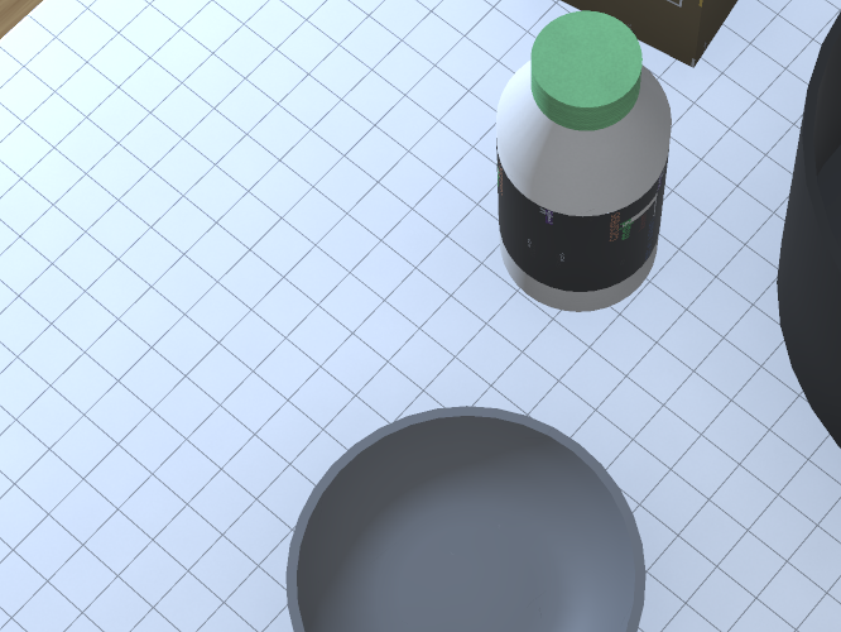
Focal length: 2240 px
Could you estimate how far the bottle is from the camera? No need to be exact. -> Roughly 61cm.
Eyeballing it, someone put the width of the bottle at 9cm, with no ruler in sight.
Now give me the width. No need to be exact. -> Roughly 5cm.
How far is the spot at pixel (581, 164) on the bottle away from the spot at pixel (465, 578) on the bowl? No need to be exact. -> Roughly 13cm.
